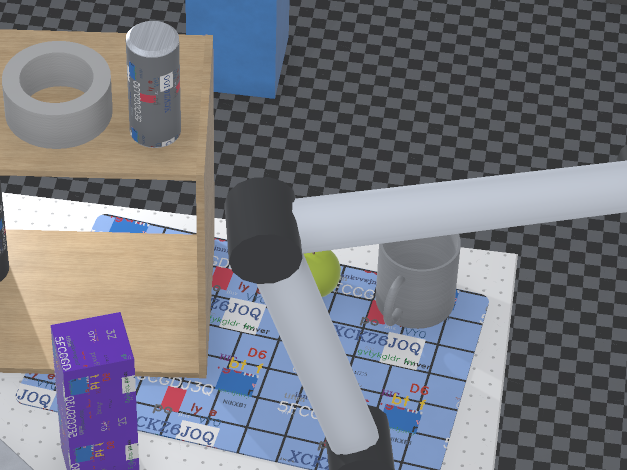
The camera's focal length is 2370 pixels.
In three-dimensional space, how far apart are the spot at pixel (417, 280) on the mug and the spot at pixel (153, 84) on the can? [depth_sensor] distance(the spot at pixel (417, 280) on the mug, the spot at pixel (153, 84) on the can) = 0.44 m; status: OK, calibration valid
0.44 m.
